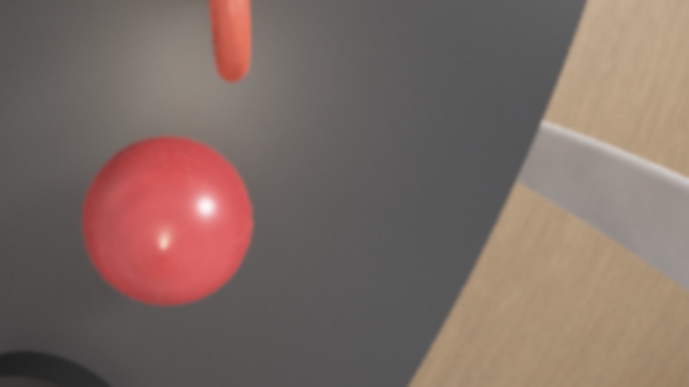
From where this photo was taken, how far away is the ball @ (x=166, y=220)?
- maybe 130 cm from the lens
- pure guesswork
18 cm
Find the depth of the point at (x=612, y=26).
122.9 cm
